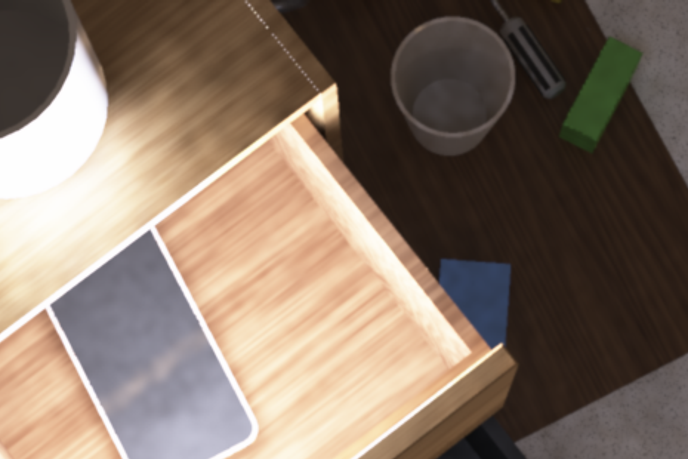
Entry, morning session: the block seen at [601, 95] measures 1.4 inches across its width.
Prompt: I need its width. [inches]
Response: 1.4 inches

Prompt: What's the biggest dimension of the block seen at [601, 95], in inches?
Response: 4.1 inches

